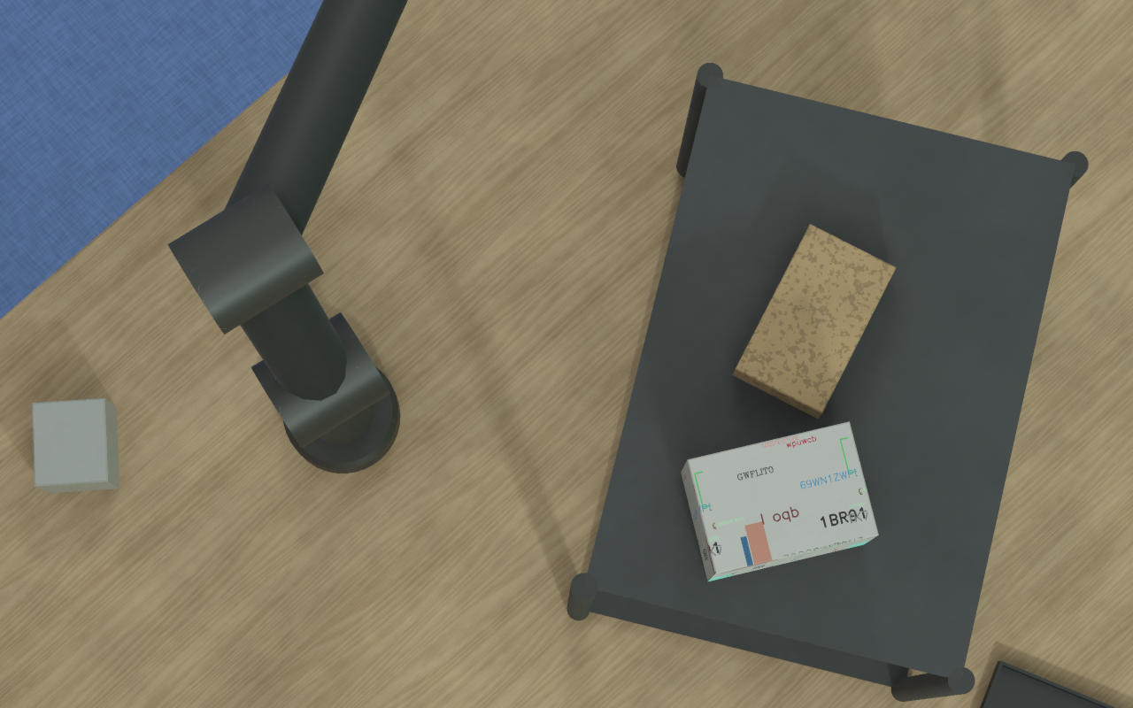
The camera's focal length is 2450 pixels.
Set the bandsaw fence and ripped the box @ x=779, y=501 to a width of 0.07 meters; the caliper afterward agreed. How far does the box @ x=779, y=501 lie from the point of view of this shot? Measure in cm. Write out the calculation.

Real span = 7.0 cm (from the question)
Edge pixels: (765, 442), (793, 561)
Apparent span = sqrt((793 - 765)**2 + (561 - 442)**2) = 122 px
Depth = focal length * real span / apparent span = 2450 * 7.0 / 122 = 140.6 cm
